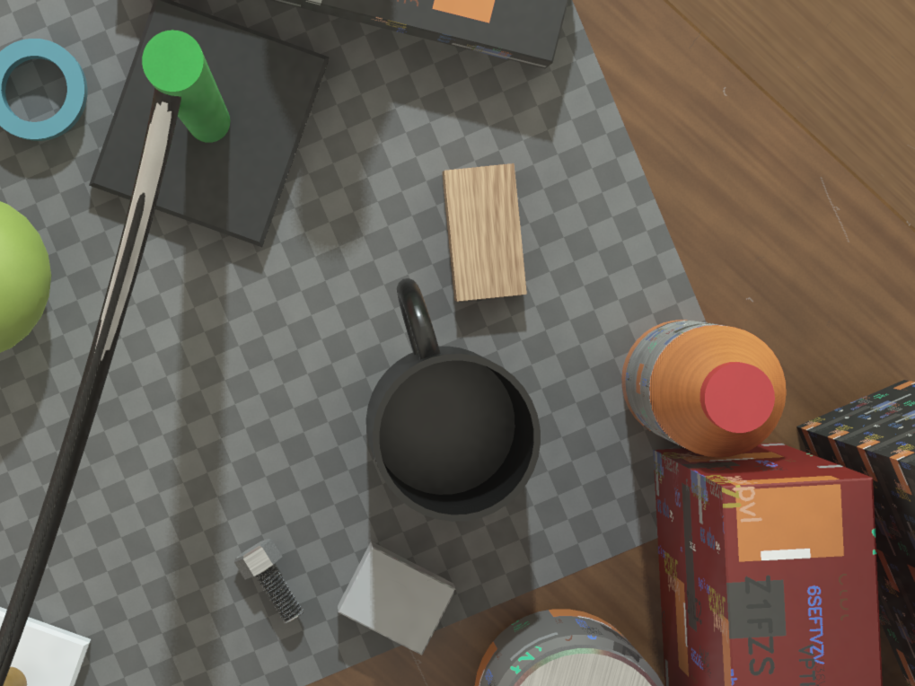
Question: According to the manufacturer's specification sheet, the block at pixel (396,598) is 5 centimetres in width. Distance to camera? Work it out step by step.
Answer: Physical size ≈ 5.0 cm (your figure)
Edge pixels: (353, 576), (439, 620)
Apparent size = √((439 − 353)² + (620 − 576)²) = 97 px
Focal length ≈ 2550 px
Depth = focal length × physical size ÷ apparent size = 2550 × 5.0 ÷ 97 = 131.4 cm
